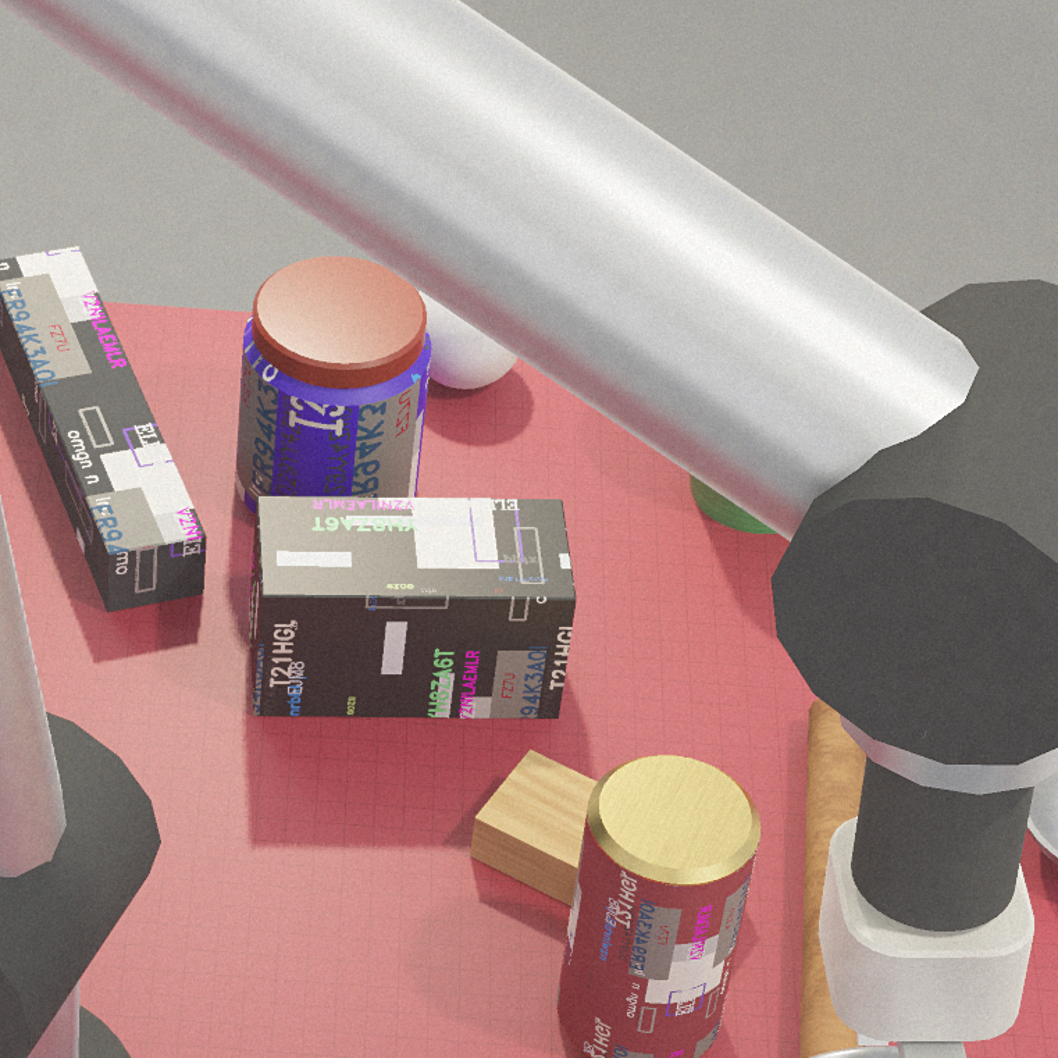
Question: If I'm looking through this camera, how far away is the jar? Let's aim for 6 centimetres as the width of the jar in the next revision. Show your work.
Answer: Actual size: about 8.3 cm
Edges: (240, 381), (426, 392)
Apparent size = sqrt((426 - 240)^2 + (392 - 381)^2) = 186 px
Focal length: about 3690 px
Distance from the camera = focal length * actual size / apparent size = 3690 * 8.3 / 186 = 164.7 cm
